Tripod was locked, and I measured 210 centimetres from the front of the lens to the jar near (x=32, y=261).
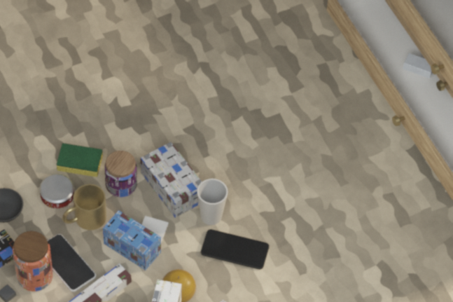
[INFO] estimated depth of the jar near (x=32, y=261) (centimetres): 210
